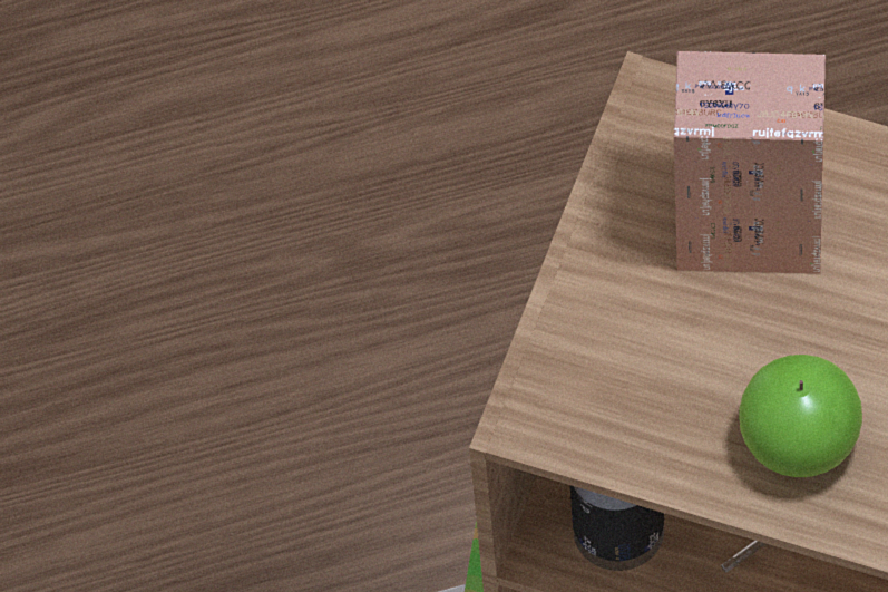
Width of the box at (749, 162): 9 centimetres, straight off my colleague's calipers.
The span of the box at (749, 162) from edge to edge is 9 centimetres.
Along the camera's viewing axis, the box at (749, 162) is 341 centimetres out.
